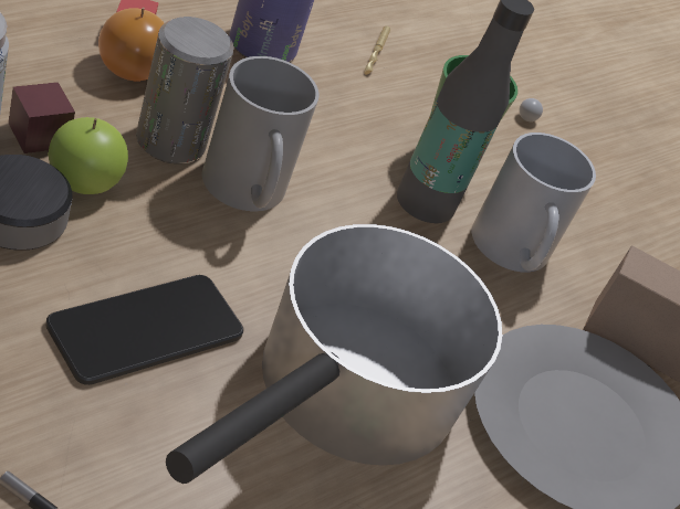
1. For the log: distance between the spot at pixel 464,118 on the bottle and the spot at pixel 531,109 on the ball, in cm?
about 25.7 cm
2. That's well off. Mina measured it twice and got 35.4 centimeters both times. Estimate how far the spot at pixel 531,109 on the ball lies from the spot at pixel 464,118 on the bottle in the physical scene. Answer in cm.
35.4 cm
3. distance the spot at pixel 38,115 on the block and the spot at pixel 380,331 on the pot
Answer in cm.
about 47.8 cm
